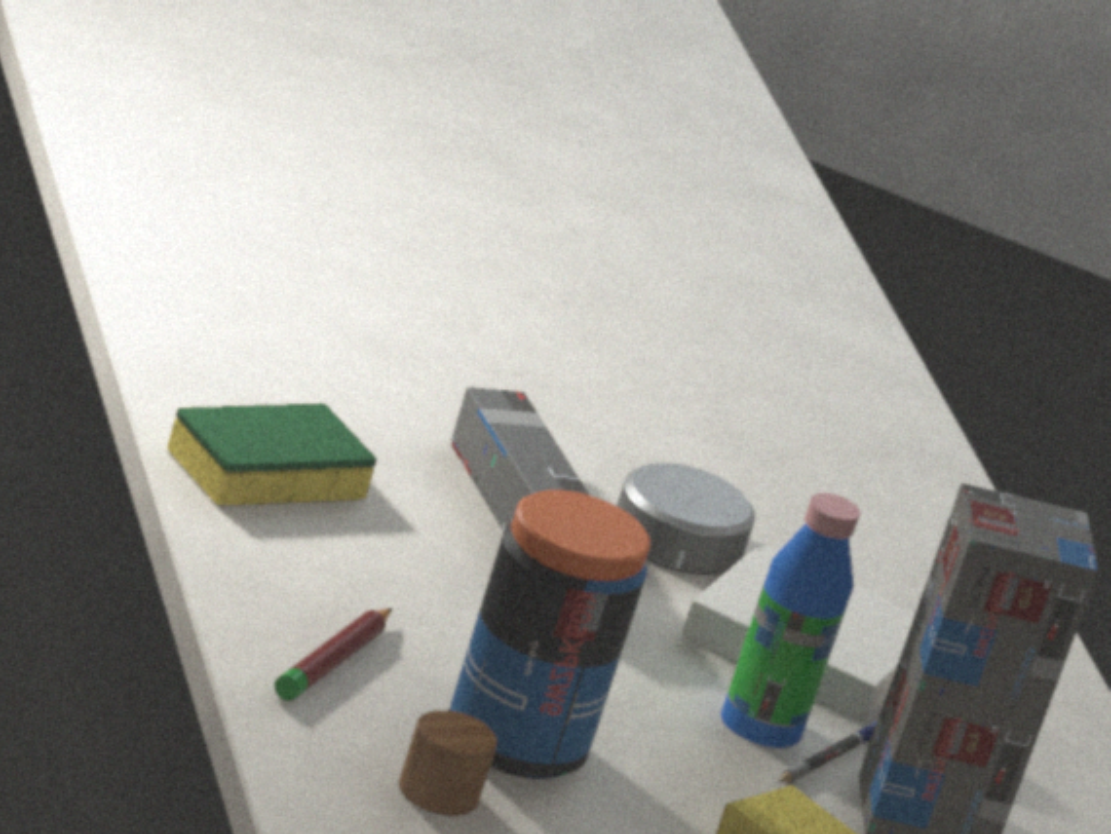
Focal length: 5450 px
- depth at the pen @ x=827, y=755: 10.5 feet.
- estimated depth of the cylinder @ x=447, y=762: 9.9 feet.
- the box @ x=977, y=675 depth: 10.1 feet.
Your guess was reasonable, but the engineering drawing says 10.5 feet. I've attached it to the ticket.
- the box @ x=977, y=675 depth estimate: 10.5 feet.
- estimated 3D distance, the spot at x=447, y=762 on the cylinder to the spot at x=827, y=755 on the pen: 1 foot.
